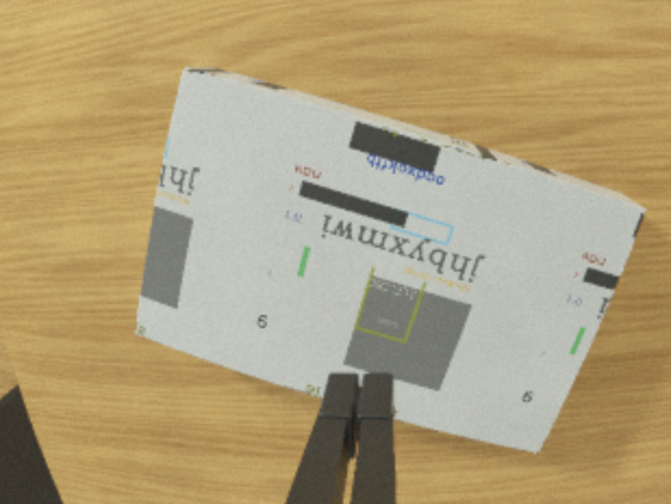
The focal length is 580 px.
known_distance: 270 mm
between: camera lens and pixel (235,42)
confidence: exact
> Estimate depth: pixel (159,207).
260 mm.
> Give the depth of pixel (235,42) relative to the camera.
270 mm.
